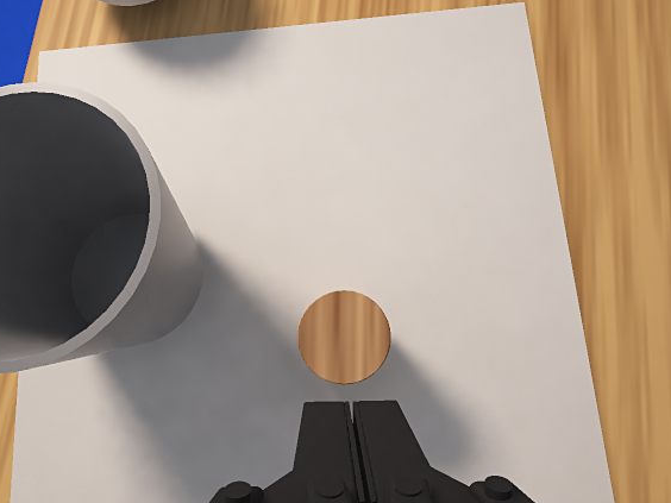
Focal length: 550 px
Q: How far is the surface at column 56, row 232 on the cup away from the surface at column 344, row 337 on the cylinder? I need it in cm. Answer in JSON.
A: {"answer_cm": 12.5}
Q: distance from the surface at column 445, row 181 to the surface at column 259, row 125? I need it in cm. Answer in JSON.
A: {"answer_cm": 8.5}
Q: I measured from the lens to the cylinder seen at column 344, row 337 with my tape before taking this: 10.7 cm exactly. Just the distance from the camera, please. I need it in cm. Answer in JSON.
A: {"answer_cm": 10.7}
